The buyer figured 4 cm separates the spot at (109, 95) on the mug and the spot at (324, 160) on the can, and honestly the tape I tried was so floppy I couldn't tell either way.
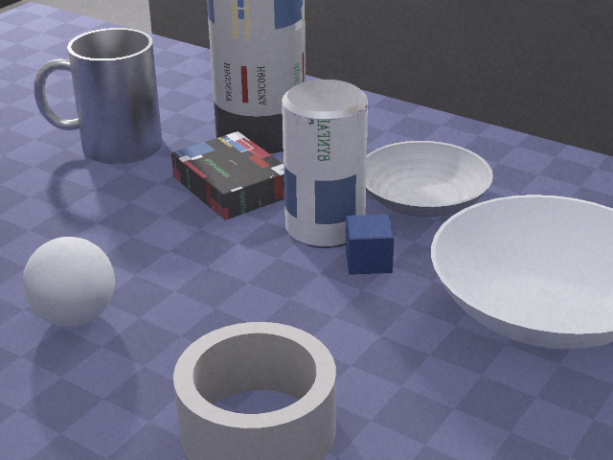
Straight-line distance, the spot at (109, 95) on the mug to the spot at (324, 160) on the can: 24 cm.
